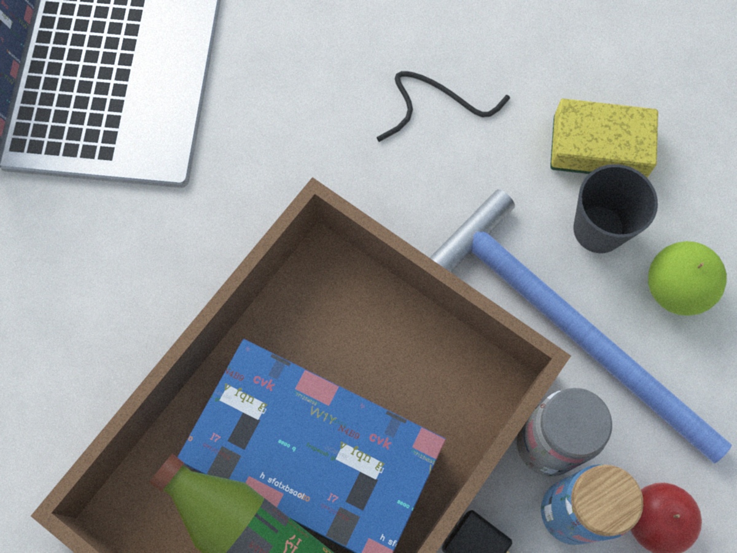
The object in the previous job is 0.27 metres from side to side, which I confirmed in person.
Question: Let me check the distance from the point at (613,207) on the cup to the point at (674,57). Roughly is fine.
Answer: I get 0.21 metres.

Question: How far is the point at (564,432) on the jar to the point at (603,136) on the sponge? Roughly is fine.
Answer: Around 0.34 metres, point to point.

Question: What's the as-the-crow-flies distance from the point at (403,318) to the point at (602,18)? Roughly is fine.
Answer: They're about 0.42 metres apart.

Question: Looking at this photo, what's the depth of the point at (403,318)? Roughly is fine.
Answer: Roughly 0.93 metres.

